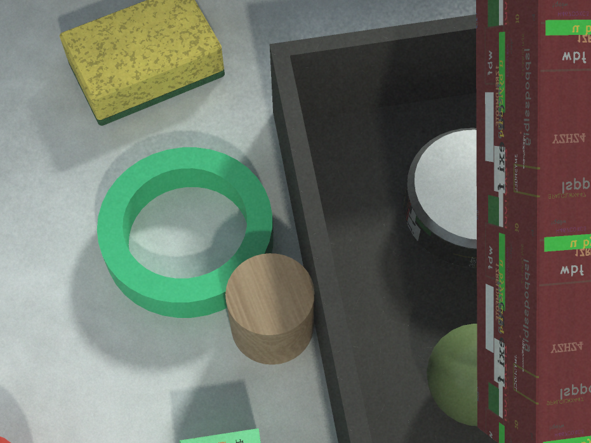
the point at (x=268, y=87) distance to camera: 0.693 meters
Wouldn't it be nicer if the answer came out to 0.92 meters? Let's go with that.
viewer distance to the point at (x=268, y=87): 0.693 meters
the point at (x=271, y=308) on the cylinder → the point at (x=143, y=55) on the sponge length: 0.206 meters
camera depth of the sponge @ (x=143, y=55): 0.665 meters
